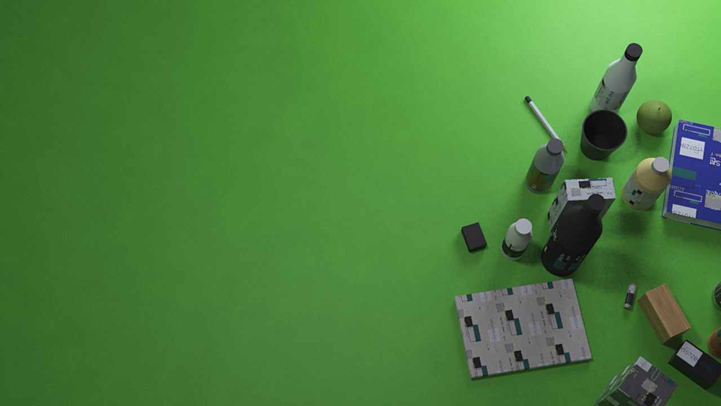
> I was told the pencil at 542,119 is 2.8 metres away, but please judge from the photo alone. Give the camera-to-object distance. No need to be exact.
2.1 metres
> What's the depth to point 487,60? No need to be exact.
2.1 metres
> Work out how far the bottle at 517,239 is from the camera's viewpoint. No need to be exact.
1.9 metres
